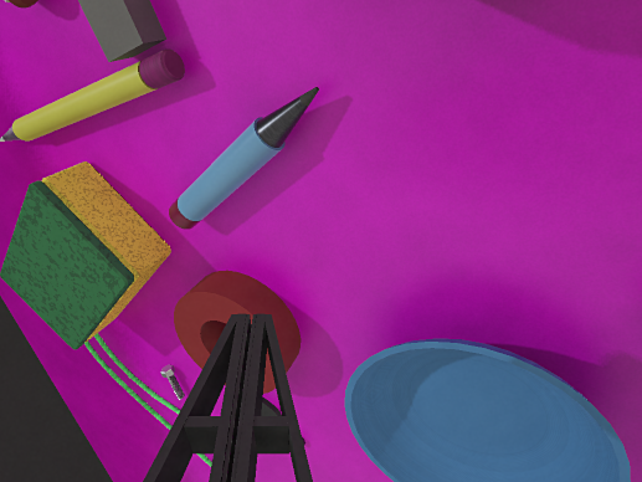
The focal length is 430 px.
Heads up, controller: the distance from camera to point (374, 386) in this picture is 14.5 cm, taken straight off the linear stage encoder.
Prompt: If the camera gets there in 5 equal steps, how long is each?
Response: 2.9 cm

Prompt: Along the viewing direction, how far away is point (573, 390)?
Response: about 10.5 cm

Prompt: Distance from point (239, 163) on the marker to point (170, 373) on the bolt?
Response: about 13.4 cm

